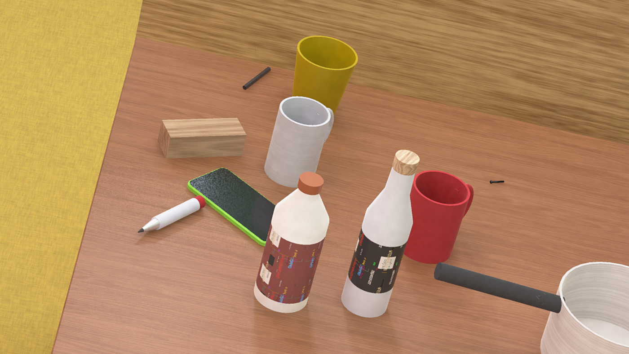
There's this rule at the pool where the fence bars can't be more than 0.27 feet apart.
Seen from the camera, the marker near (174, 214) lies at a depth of 8.5 feet.
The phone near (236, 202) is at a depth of 8.7 feet.
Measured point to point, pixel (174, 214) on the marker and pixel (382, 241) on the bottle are 1 foot apart.
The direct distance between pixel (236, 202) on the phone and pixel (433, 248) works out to 0.9 feet.
